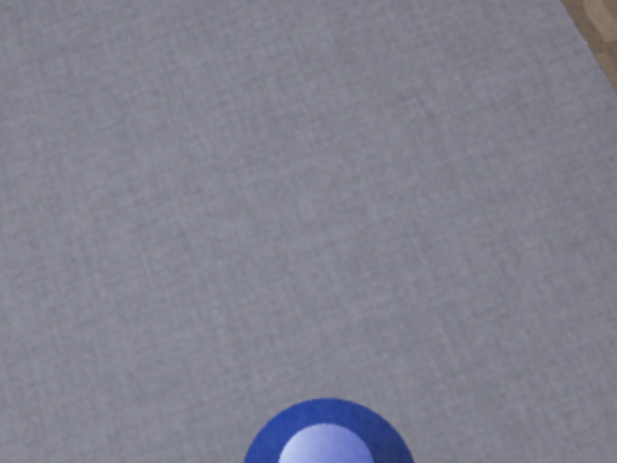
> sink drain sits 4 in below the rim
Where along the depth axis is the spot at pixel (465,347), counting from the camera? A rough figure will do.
approximately 18 in
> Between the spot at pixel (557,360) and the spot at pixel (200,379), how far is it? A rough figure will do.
approximately 8 in
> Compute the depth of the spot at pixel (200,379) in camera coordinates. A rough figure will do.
approximately 18 in
